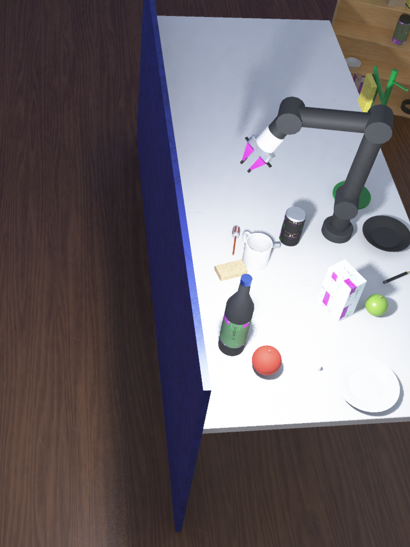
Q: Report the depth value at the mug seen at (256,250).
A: ~2.43 m.
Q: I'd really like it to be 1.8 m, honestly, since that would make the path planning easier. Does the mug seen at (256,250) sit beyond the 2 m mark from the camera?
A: Yes.
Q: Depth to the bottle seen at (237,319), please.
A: ~2.03 m.
